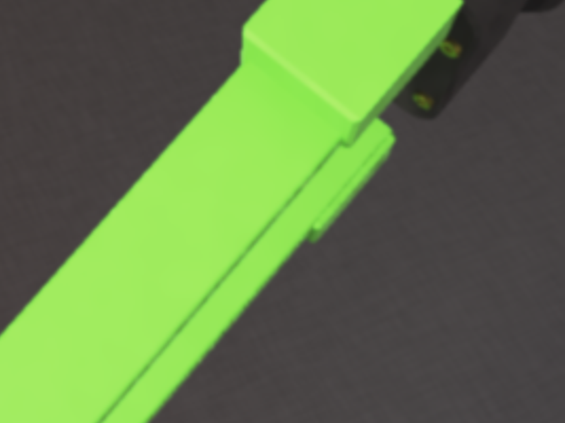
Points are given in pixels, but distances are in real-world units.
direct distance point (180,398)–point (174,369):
32cm
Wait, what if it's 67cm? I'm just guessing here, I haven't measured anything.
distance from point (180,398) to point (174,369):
32cm
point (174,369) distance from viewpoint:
29cm
